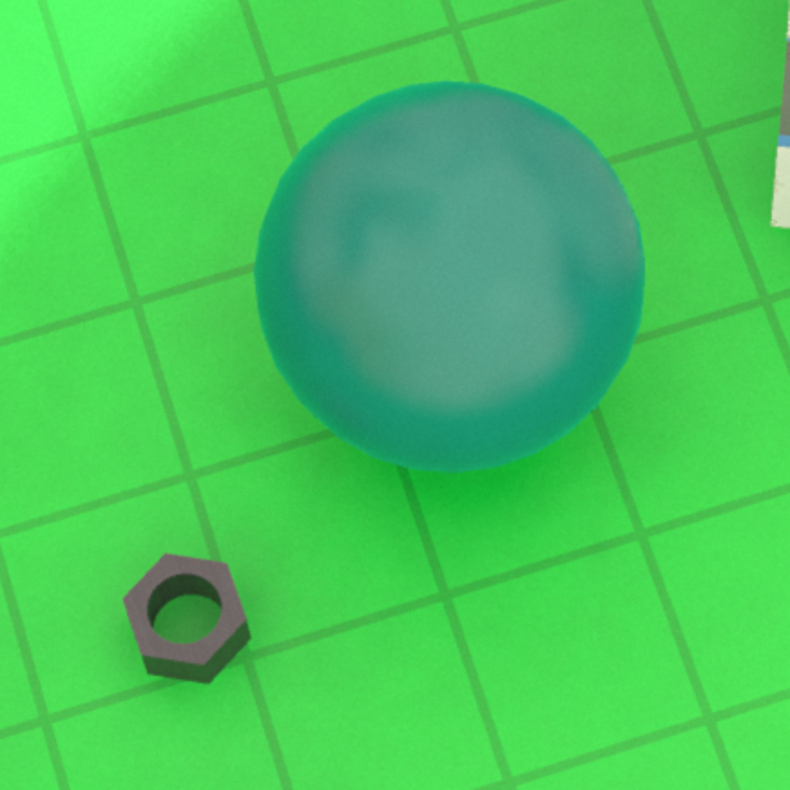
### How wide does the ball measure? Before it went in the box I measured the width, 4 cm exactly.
4 cm

